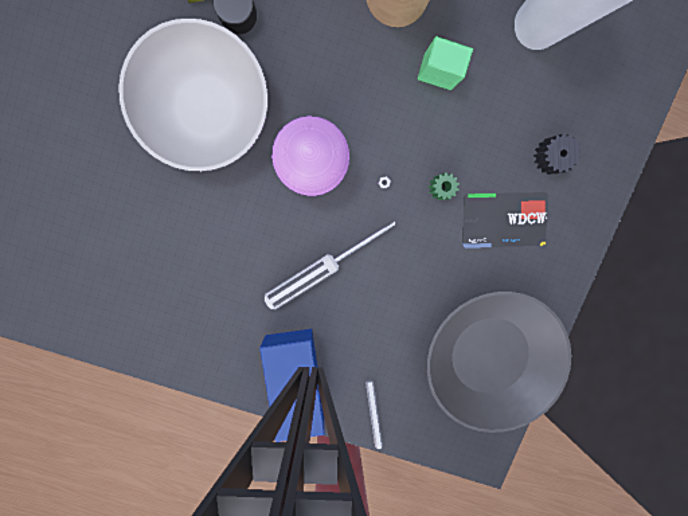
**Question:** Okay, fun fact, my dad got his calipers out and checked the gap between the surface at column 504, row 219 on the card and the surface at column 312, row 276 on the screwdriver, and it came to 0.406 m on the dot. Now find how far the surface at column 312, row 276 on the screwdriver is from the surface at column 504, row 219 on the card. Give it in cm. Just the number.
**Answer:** 40.6

